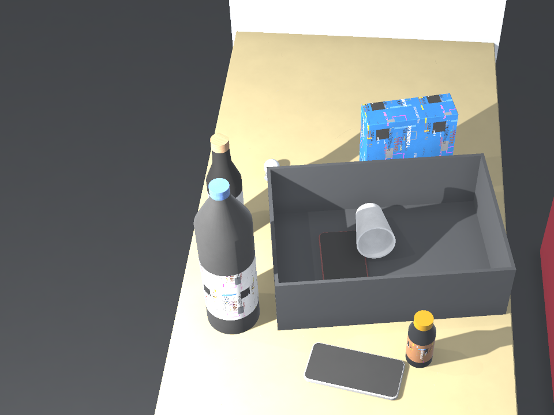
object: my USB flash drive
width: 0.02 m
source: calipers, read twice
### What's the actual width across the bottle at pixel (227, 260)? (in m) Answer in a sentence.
The span of the bottle at pixel (227, 260) from edge to edge is 0.08 m.

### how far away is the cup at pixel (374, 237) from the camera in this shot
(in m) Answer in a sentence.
The camera sees the cup at pixel (374, 237) at a depth of 1.75 m.

